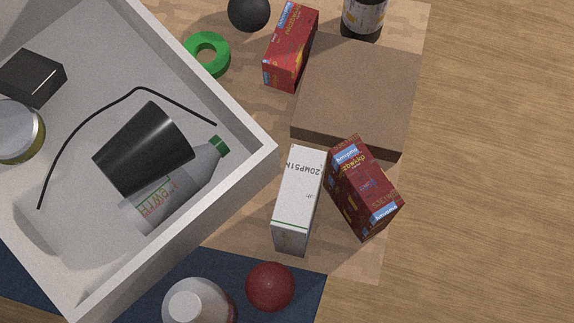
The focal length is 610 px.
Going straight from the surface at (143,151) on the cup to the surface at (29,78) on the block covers 22.3 cm.
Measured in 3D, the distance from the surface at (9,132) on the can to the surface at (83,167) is 10.2 cm.
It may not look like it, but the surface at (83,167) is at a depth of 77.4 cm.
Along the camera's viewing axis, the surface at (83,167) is 77.4 cm out.
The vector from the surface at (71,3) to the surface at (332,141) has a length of 39.8 cm.
